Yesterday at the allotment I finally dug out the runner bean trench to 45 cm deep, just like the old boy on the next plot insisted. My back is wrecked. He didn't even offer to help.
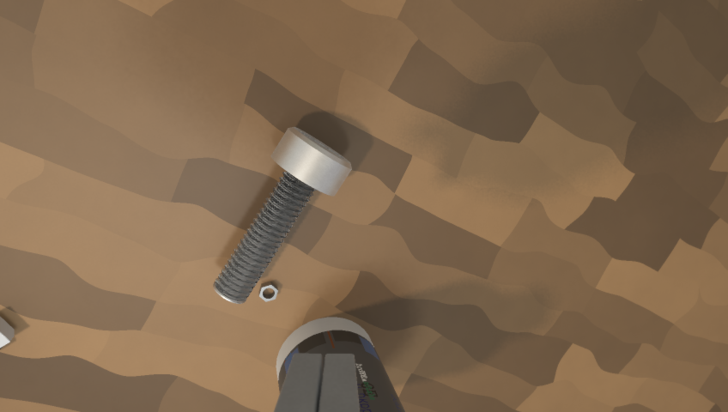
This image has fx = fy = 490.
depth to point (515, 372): 36 cm
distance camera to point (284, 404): 12 cm
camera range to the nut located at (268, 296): 29 cm
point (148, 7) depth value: 23 cm
